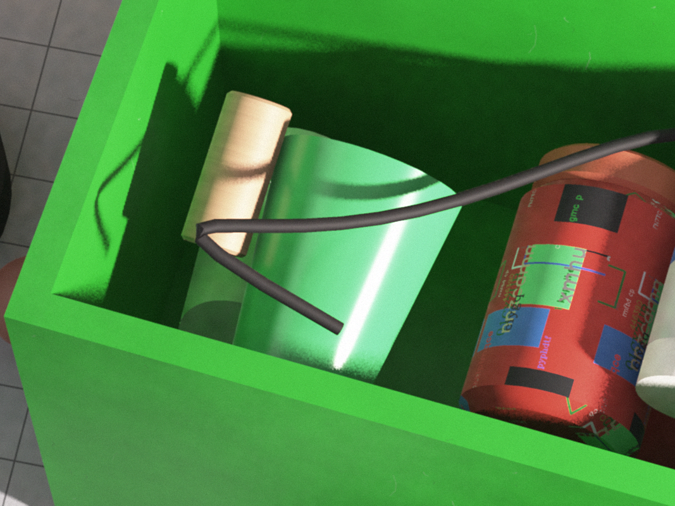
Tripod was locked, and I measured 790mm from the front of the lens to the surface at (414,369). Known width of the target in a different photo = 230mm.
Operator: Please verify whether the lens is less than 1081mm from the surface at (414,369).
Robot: yes
